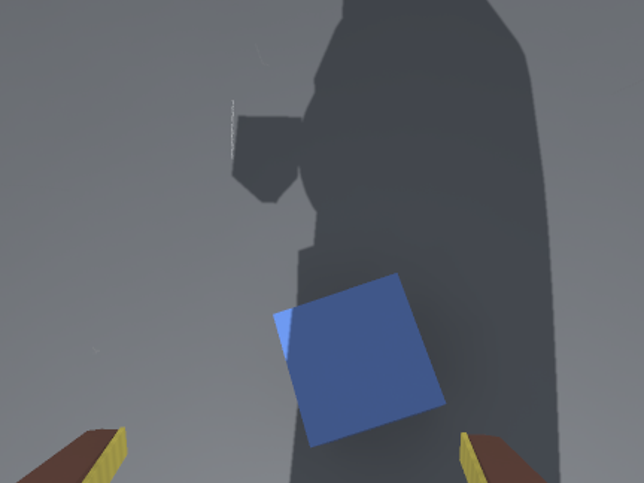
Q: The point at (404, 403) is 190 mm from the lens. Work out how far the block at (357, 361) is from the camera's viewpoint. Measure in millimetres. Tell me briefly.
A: 197 mm from the camera.
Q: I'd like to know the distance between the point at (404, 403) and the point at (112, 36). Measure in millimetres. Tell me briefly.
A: Straight line: 271 mm.
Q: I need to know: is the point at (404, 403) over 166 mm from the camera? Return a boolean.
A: True
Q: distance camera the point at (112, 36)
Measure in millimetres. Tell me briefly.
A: 324 mm.
